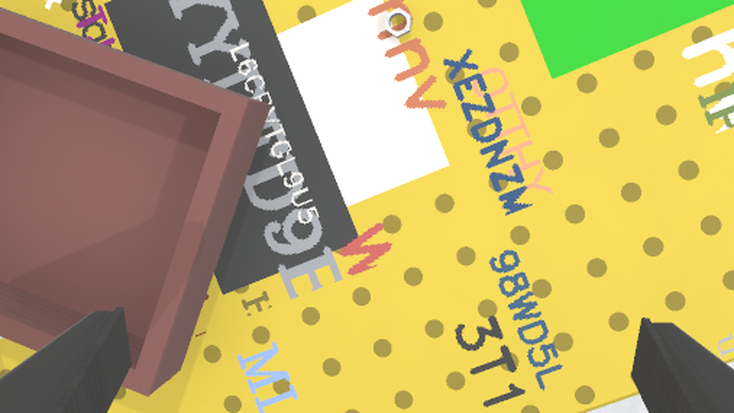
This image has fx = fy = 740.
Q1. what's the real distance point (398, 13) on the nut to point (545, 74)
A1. 0.061 m.

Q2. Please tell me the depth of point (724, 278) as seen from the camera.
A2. 0.282 m.

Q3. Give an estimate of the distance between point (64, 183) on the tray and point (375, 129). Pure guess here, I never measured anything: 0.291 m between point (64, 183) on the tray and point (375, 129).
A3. 0.131 m.

